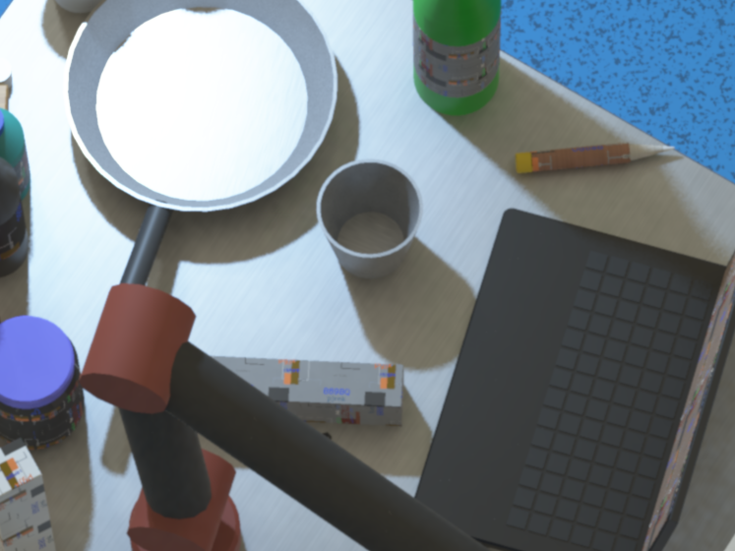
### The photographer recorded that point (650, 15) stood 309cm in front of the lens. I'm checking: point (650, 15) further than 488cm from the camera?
No.

